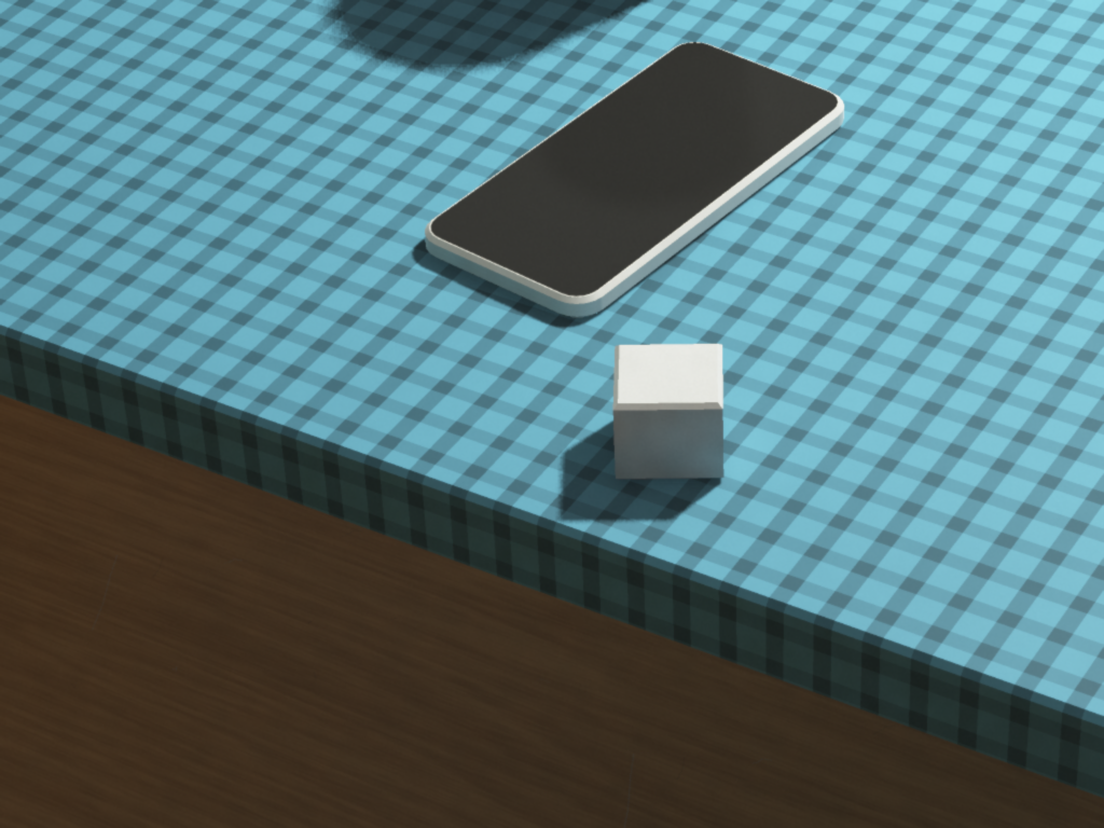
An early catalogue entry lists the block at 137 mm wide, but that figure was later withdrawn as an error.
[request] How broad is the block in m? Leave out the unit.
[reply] 0.032
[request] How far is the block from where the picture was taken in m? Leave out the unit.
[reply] 0.975
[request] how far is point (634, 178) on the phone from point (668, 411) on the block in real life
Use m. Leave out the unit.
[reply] 0.148
